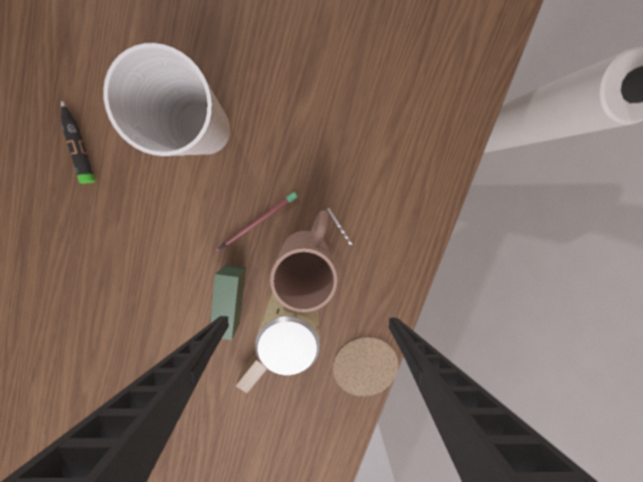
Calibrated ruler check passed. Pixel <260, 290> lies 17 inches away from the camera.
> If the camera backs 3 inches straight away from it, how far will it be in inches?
20 inches
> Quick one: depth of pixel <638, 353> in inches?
Roughly 18 inches
